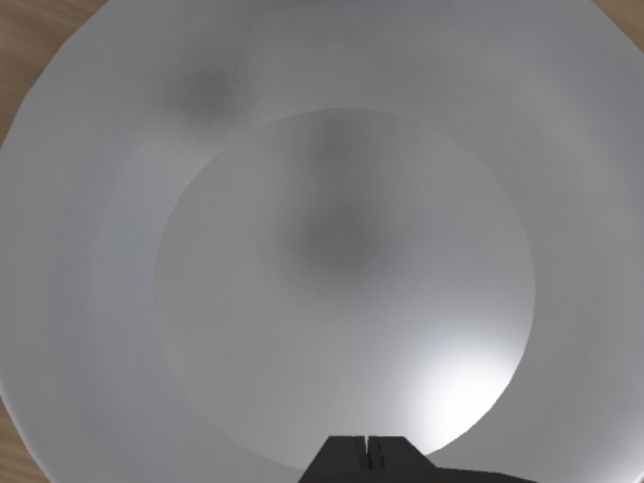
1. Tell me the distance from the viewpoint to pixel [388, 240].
Approximately 19.3 cm.
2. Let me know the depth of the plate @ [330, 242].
Approximately 19.4 cm.
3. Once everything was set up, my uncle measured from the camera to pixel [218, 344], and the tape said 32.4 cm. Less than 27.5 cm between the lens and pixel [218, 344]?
No.
